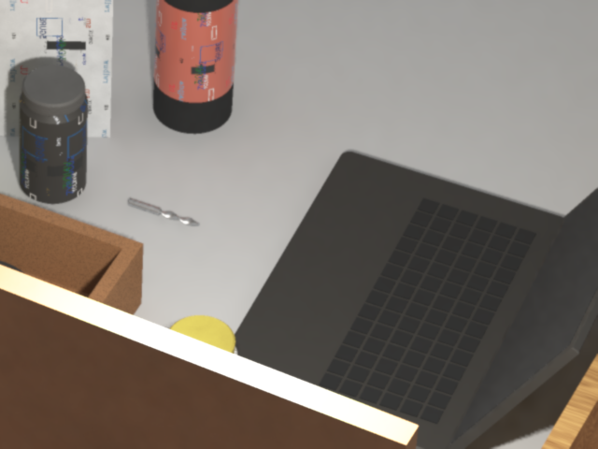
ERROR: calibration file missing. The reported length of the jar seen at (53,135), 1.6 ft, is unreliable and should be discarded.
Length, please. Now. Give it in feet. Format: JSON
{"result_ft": 0.4}

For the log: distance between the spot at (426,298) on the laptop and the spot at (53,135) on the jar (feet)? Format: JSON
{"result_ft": 1.2}

